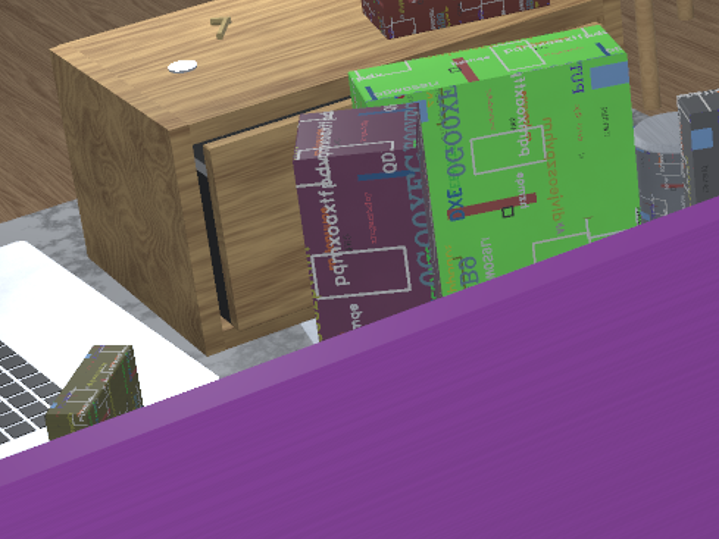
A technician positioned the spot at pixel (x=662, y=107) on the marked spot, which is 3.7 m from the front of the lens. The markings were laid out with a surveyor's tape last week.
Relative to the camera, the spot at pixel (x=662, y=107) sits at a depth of 3.7 m.
